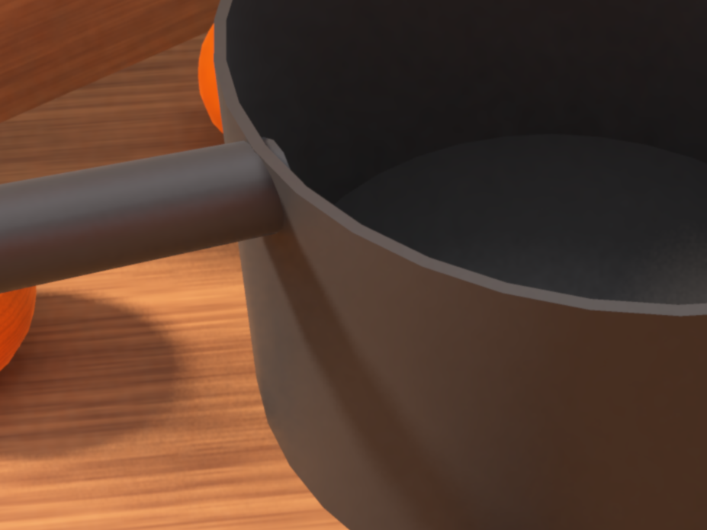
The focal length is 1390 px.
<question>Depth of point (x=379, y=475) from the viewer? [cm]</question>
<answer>34 centimeters</answer>
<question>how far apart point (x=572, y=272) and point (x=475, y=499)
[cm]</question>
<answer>13 centimeters</answer>
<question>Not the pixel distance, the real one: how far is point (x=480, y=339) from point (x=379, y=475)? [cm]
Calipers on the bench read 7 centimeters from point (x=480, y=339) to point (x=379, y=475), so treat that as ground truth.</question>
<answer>7 centimeters</answer>
